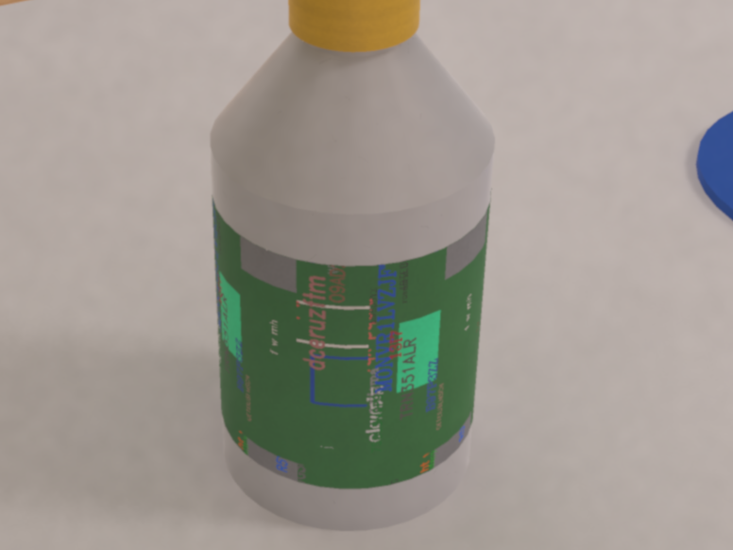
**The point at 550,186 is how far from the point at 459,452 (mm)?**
Around 156 mm, point to point.

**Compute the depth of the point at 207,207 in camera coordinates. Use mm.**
The camera is 532 mm from the point at 207,207.

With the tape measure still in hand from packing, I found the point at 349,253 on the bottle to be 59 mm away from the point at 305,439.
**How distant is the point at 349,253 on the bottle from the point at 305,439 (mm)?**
Straight line: 59 mm.

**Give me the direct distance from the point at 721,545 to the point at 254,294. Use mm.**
It comes to 138 mm.

